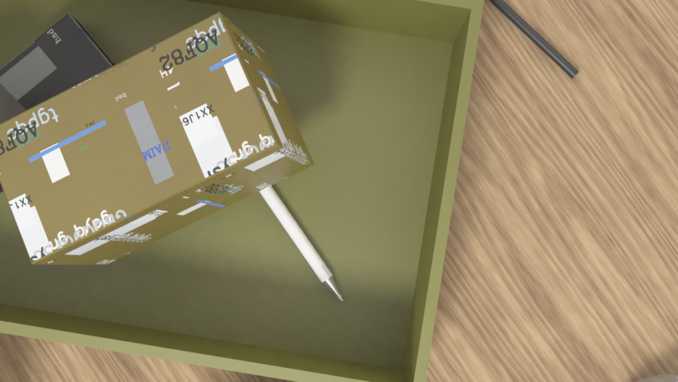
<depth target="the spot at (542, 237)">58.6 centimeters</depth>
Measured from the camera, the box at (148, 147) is 45.2 centimeters away.
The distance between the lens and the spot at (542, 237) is 58.6 centimeters.
